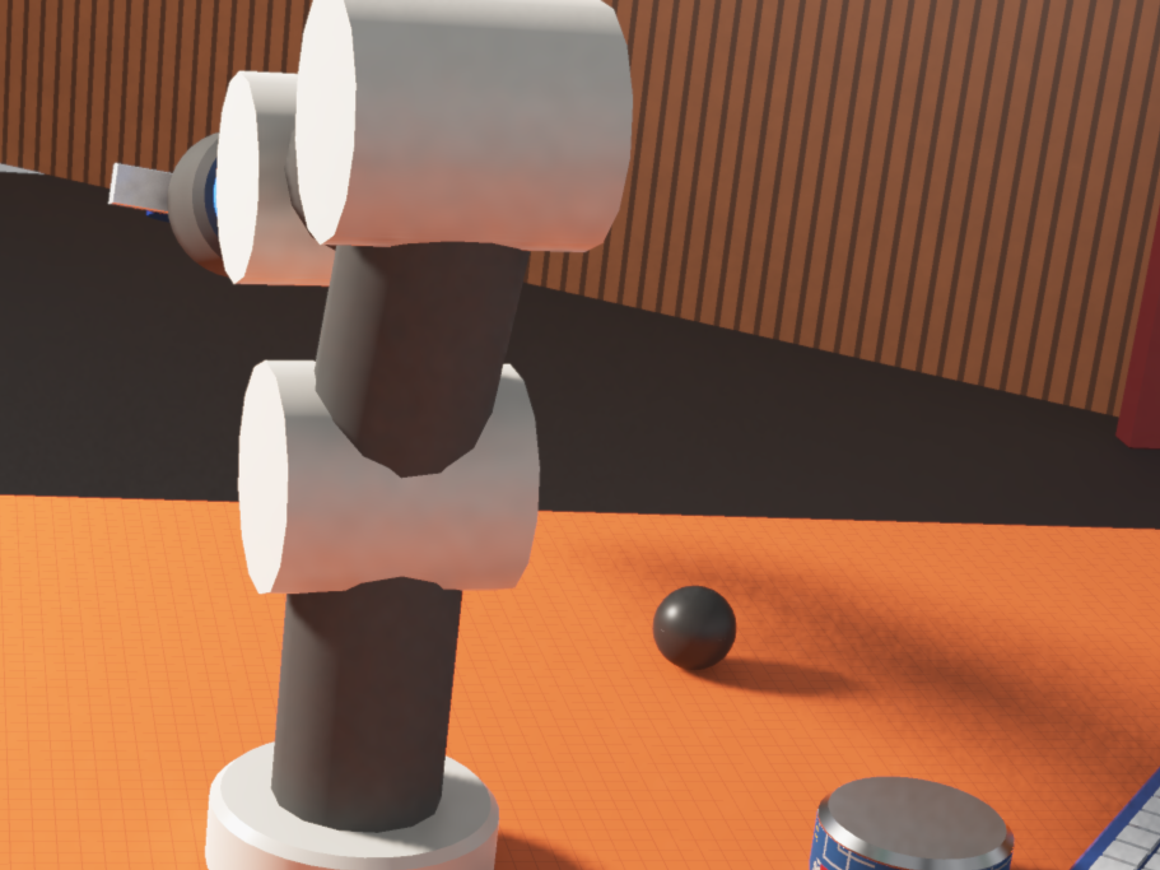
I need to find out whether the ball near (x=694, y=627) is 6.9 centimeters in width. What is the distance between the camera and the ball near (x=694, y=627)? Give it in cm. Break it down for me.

Real span ≈ 4.2 cm
Edges: (652, 627), (736, 627)
Span in the image = 736 - 652 = 84 px
Focal length ≈ 2650 px
Distance = focal length · real span / span in the image = 2650 · 4.2 / 84 = 132.5 cm
